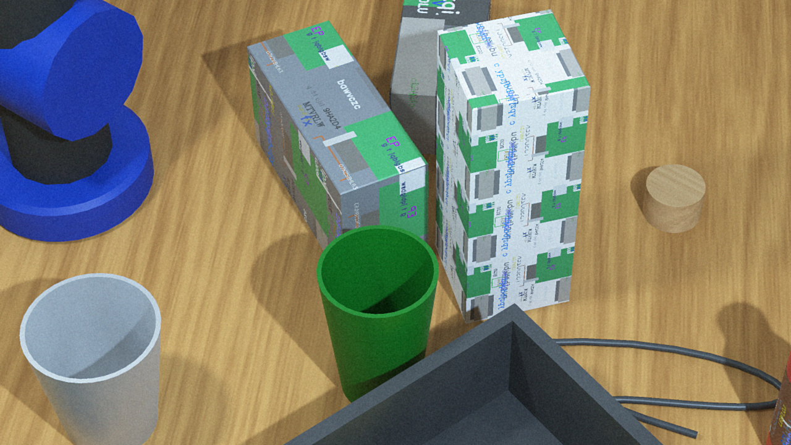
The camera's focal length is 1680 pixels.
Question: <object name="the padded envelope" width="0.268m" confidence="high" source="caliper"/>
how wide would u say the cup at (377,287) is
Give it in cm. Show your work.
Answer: Distance from the camera ≈ 102.4 cm
Endpoints: (327, 321), (434, 296)
Span in the image = √((434 − 327)² + (321 − 296)²) = 110 px
Actual span = distance from the camera × span in the image ÷ focal length = 102.4 × 110 ÷ 1680 = 6.7 cm
